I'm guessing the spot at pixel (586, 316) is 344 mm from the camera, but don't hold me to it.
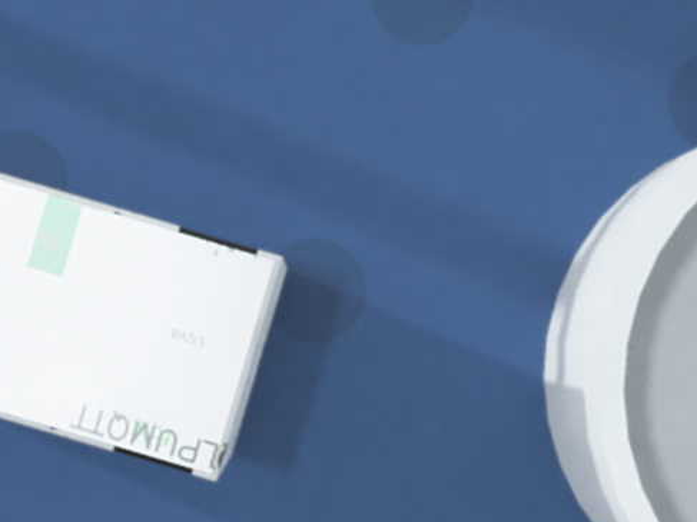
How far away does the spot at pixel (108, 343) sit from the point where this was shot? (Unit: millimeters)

375

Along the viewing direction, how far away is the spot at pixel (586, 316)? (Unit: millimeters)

400

